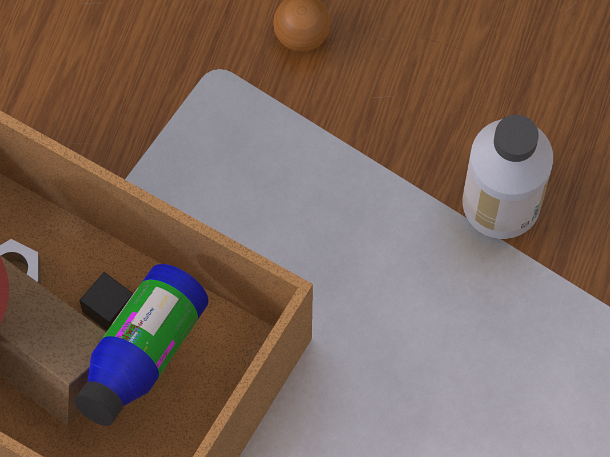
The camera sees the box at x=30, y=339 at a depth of 5 ft.
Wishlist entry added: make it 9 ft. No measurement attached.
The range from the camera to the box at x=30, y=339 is 5 ft.
